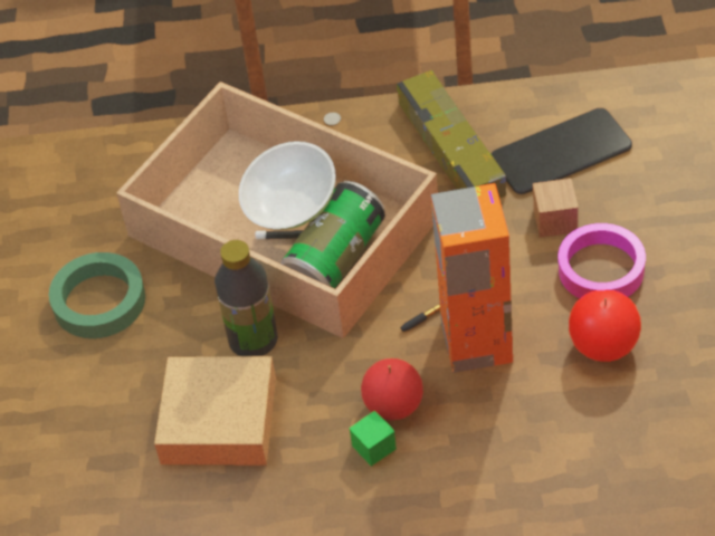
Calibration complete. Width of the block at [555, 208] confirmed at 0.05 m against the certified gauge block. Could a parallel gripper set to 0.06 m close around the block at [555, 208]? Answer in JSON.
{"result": true}

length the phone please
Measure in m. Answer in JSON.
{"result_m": 0.16}

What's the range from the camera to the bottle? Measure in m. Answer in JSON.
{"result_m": 2.08}

